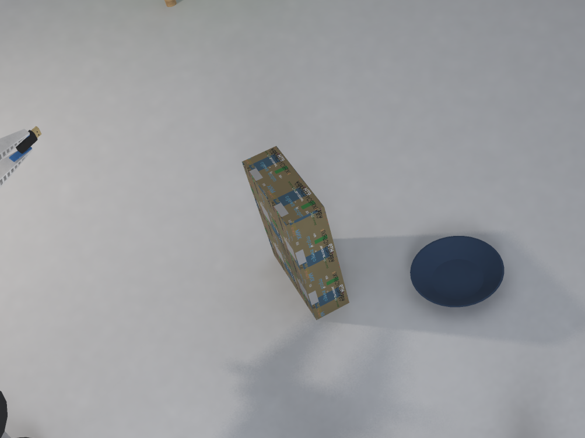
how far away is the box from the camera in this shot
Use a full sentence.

Seen from the camera, the box lies at a depth of 1.035 metres.

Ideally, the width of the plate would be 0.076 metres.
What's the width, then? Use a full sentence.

In reality, the plate is 0.141 metres wide.

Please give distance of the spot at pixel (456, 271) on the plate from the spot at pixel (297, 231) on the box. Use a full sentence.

The direct distance between the spot at pixel (456, 271) on the plate and the spot at pixel (297, 231) on the box works out to 0.289 metres.

